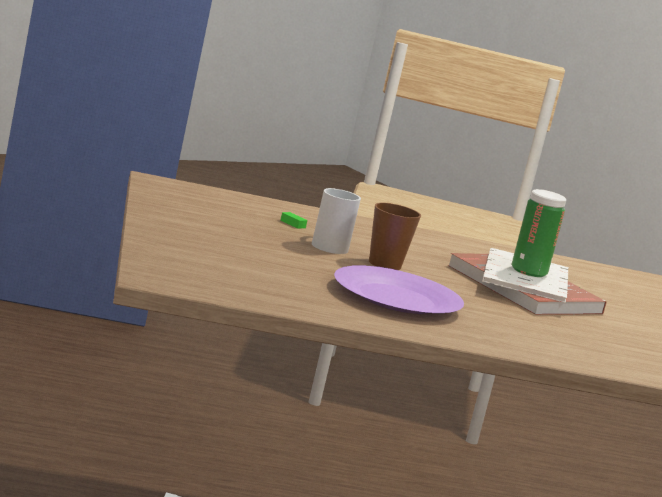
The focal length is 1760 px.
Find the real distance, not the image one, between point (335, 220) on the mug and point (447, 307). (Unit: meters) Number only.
0.31

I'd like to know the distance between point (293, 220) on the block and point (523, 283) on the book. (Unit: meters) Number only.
0.45

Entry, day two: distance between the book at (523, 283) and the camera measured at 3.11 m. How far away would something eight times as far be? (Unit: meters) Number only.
24.88

